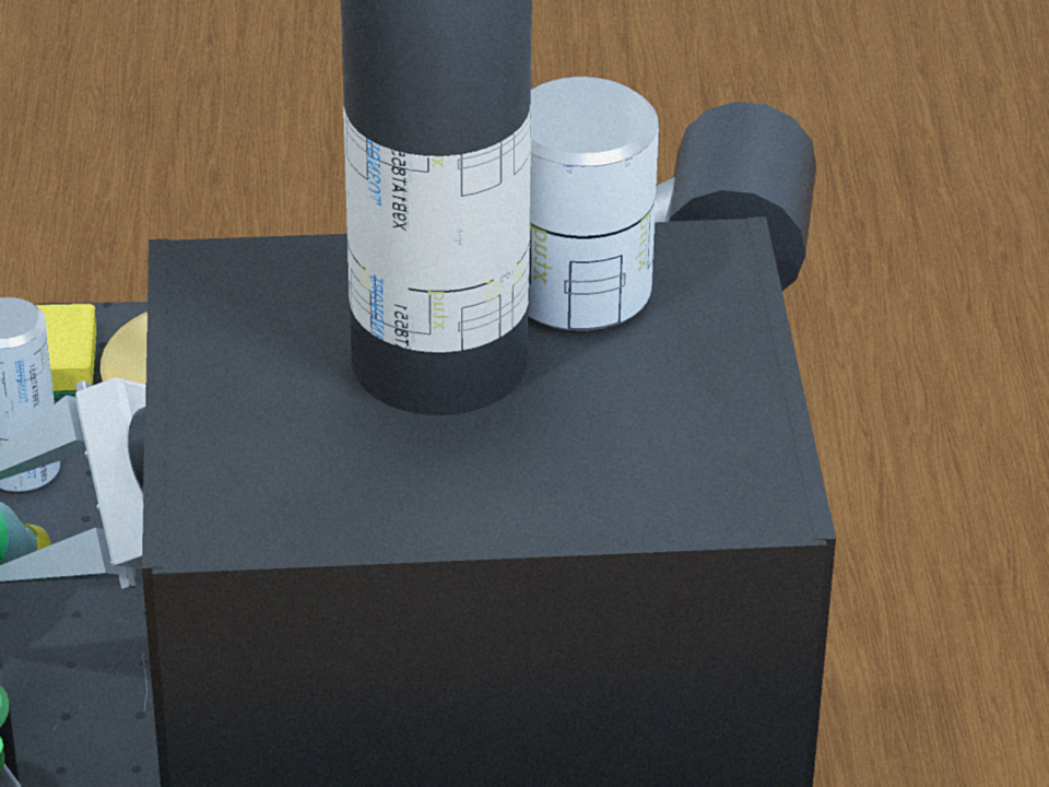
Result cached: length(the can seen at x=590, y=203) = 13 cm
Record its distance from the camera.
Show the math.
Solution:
Actual size = 13.0 cm (given)
Endpoints: (590, 330), (595, 78)
Size in pixels = √((595 − 590)² + (330 − 78)²) = 252 px
Focal length ≈ 3310 px
Depth = focal length × actual size ÷ size in pixels = 3310 × 13.0 ÷ 252 = 170.8 cm
